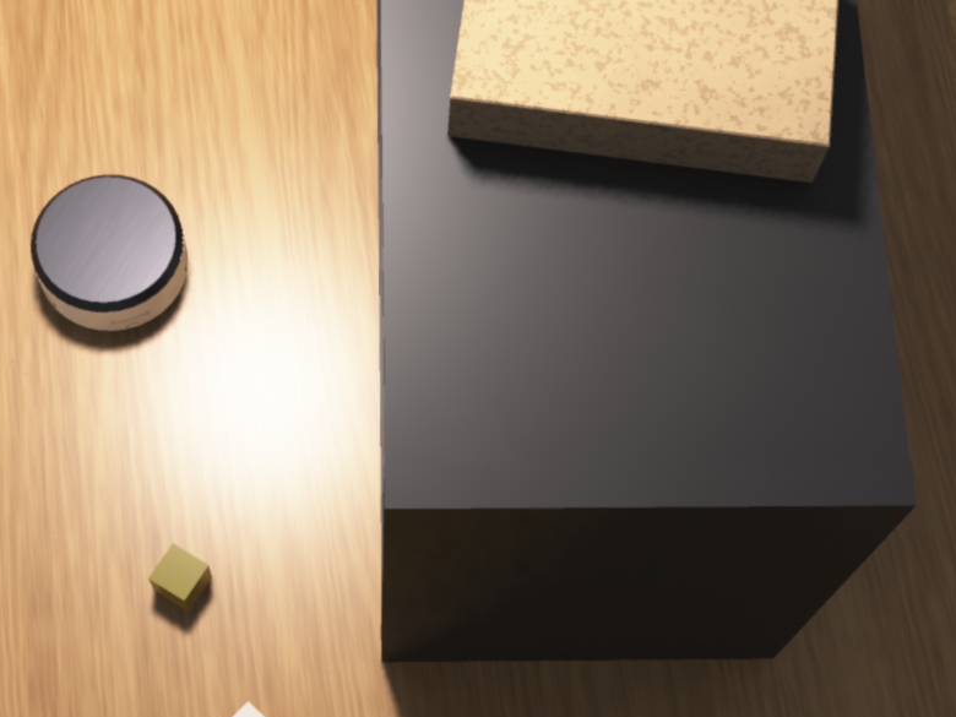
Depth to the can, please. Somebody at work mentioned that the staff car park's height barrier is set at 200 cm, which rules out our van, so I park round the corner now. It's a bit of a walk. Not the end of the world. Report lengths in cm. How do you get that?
Physical size ~ 8.3 cm
Endpoints: (36, 271), (183, 234)
Apparent size = sqrt((183 - 36)**2 + (271 - 234)**2) = 152 px
Focal length ~ 1780 px
Distance = focal length * physical size / apparent size = 1780 * 8.3 / 152 = 97.2 cm
